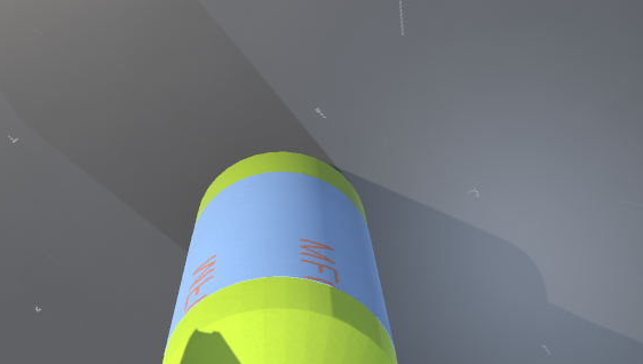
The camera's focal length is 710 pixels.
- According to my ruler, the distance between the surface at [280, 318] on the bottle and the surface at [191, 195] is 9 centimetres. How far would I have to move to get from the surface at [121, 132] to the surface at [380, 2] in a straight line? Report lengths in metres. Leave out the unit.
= 0.086
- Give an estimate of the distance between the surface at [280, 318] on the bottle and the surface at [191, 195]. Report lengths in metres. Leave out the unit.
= 0.09
